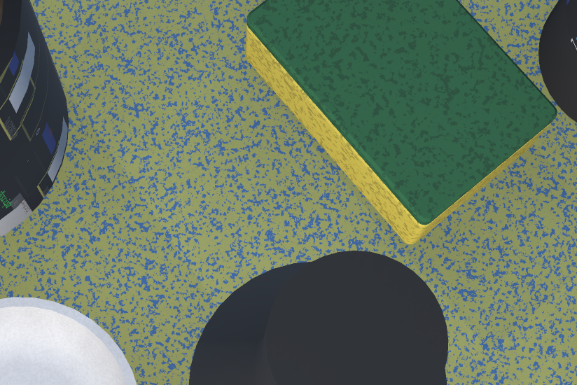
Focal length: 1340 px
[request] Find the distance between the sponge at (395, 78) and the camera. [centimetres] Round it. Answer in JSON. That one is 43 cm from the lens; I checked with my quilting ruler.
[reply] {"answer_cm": 43}
